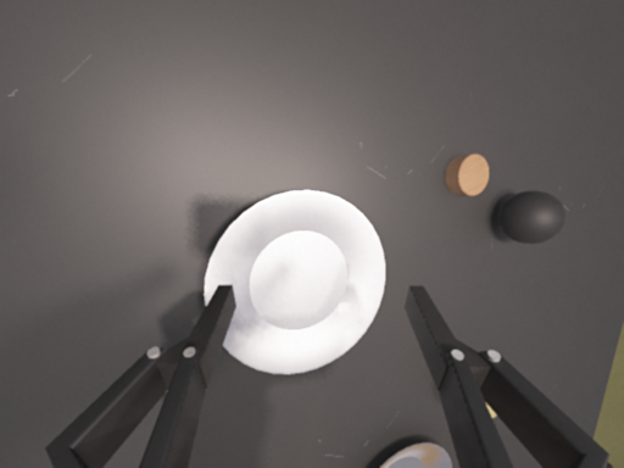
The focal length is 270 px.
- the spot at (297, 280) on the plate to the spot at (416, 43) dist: 27.9 cm
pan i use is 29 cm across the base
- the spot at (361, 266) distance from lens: 29.3 cm
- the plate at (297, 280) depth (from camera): 27.7 cm
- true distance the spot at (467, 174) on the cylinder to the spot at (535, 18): 22.7 cm
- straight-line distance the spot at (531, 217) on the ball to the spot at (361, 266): 20.8 cm
